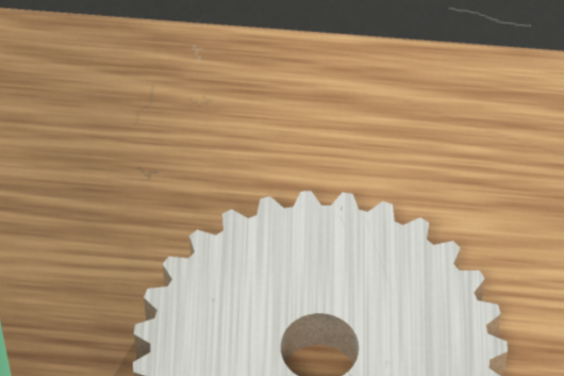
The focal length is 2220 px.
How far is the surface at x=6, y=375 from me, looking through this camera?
10.2 in
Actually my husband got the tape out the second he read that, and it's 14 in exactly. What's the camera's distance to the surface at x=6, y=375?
14 in
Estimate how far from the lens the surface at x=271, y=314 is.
18.7 in
